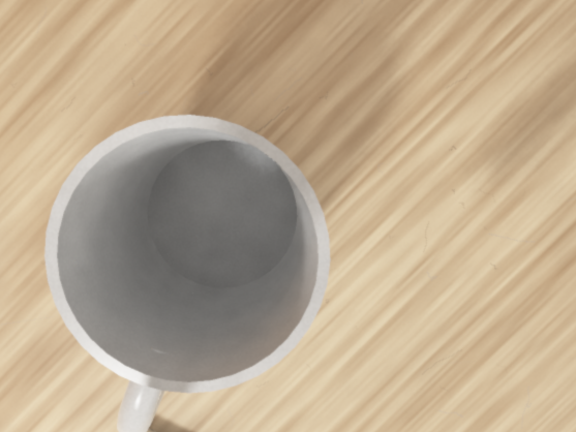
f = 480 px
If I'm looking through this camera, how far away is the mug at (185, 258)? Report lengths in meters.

around 0.216 meters

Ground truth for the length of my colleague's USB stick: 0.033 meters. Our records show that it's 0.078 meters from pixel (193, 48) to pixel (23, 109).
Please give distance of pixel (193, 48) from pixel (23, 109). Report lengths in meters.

0.078 meters

